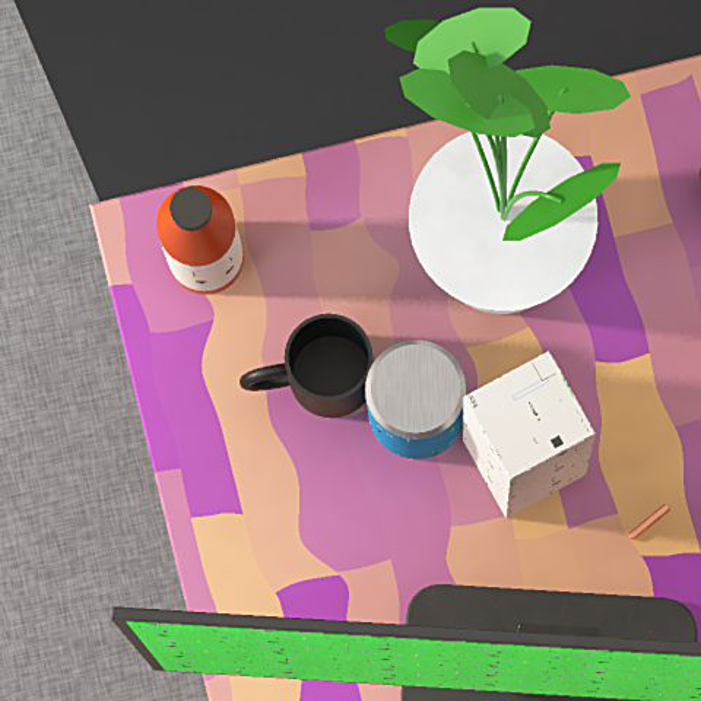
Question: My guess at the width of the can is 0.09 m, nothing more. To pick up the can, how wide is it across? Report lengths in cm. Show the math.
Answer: Depth ≈ 281.2 cm
Edges: (367, 400), (463, 400)
Span in pixels = 463 − 367 = 96 px
Focal length ≈ 3830 px
Actual span = depth × span in pixels / focal length = 281.2 × 96 / 3830 = 7.0 cm
